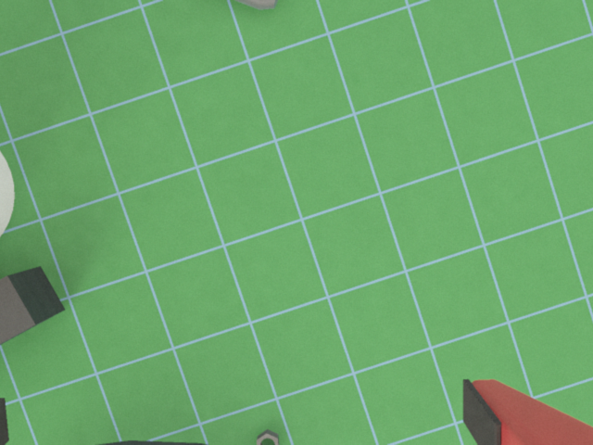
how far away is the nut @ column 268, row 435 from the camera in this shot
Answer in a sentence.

It's about 26.4 centimetres away.

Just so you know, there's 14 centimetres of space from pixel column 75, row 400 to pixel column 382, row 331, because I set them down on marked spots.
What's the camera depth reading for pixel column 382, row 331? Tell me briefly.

25.9 centimetres from the camera.

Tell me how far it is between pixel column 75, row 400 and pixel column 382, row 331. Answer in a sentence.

The stated value is 14 centimetres.

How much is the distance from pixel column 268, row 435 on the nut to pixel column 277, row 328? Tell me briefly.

4.7 centimetres

